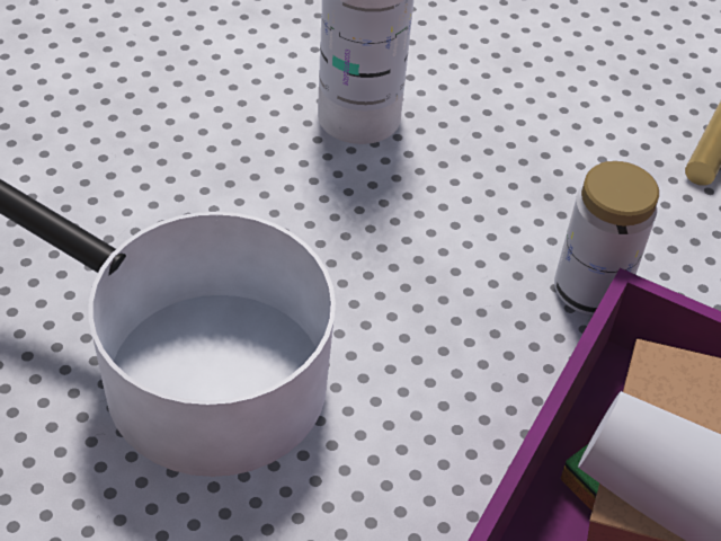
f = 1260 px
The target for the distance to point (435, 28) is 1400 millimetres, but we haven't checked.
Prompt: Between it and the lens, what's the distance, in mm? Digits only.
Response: 1226

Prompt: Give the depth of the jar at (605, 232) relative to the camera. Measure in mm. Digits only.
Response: 927

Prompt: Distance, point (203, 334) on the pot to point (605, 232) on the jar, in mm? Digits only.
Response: 313

